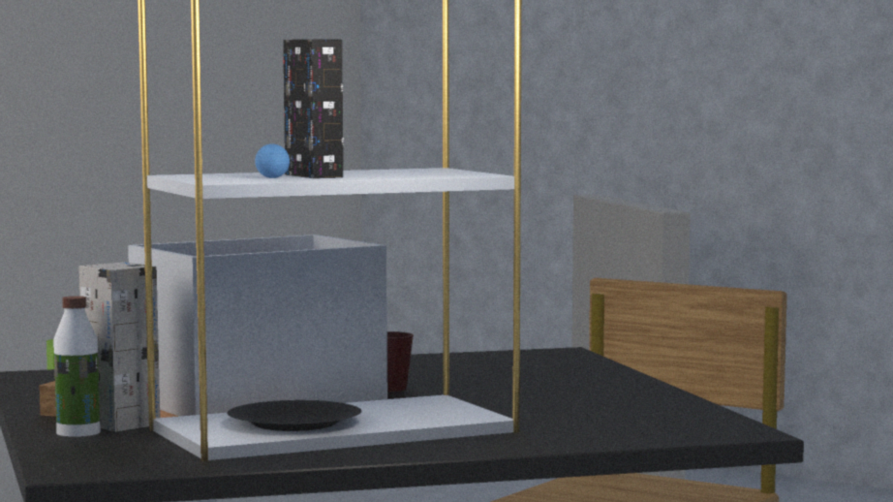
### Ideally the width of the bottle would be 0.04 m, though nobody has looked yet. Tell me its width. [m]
0.05

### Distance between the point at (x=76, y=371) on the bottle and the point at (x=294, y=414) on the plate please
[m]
0.28

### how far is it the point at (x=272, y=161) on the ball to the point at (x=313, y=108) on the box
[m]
0.08

